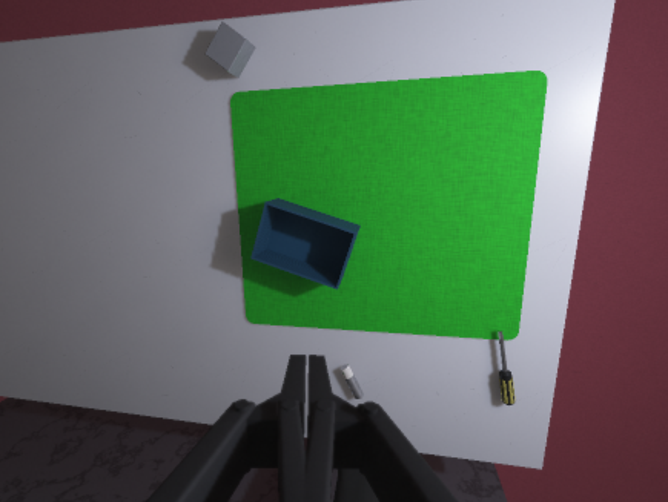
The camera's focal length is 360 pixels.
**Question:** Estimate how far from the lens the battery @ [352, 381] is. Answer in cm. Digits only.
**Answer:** 51.8

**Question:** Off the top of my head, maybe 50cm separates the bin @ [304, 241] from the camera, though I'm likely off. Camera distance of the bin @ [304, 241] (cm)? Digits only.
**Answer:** 49

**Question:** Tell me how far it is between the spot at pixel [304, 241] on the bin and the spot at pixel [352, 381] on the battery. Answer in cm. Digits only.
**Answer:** 21

